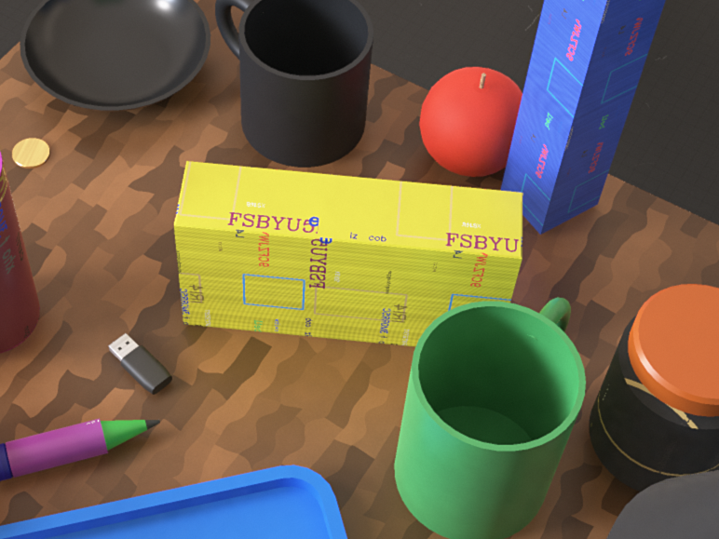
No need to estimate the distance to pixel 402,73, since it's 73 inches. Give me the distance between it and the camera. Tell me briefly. From what you told me, 73 inches.
